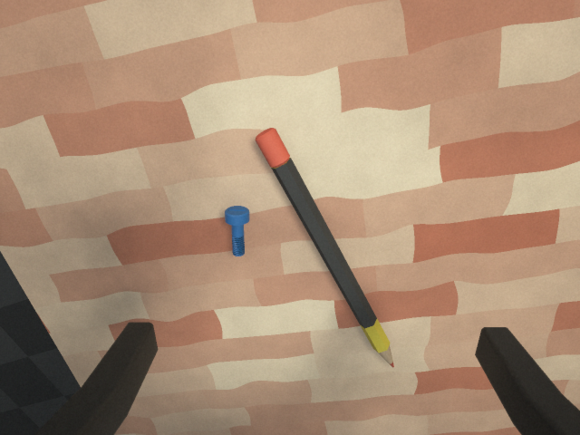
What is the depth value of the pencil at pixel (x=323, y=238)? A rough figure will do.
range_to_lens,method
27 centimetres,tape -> 27 centimetres
